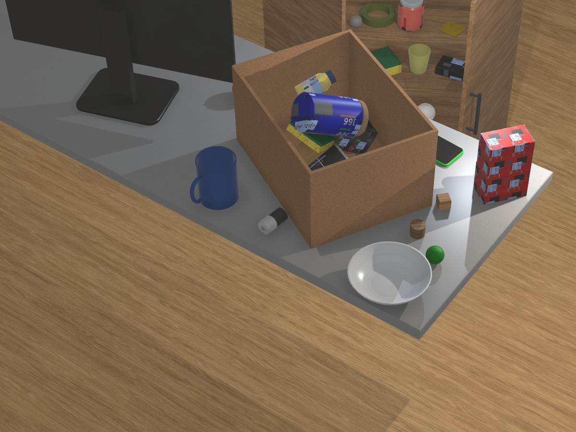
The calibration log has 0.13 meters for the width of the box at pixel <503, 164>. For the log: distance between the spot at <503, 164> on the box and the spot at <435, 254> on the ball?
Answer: Straight line: 0.29 meters.
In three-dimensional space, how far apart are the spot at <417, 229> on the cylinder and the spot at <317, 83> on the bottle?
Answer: 0.44 meters
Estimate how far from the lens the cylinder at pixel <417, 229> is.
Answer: The camera is 2.93 meters from the cylinder at pixel <417, 229>.
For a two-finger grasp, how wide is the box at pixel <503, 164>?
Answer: 0.13 meters
